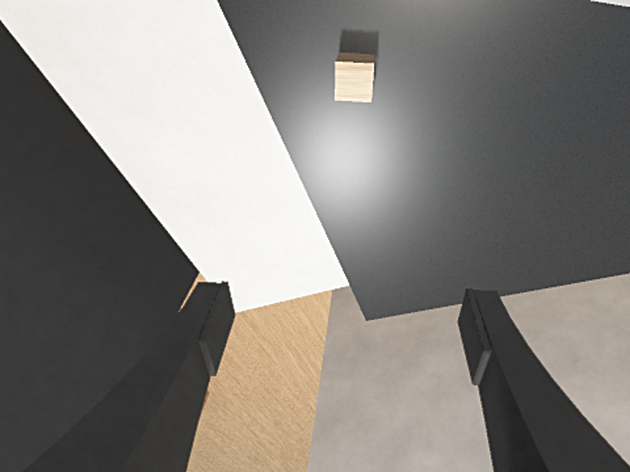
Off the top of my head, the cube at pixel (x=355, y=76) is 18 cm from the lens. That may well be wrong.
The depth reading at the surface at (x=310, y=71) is 31.2 cm.
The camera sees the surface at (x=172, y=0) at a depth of 29.7 cm.
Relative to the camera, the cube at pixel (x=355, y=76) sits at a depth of 28.4 cm.
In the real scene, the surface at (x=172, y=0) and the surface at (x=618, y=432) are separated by 61.4 cm, point to point.
